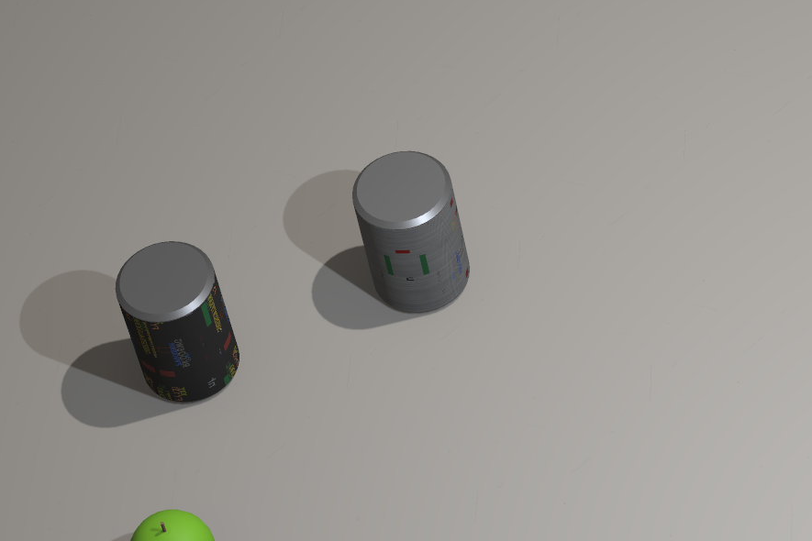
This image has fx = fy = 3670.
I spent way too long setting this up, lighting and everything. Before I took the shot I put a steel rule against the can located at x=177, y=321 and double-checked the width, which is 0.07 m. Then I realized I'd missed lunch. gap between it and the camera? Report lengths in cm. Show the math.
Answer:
Actual size ≈ 7.0 cm (your figure)
Edge pixels: (130, 337), (225, 306)
Size in the image = sqrt((225 - 130)^2 + (337 - 306)^2) = 100 px
Depth = focal length * actual size / size in the image = 3670 * 7.0 / 100 = 256.9 cm
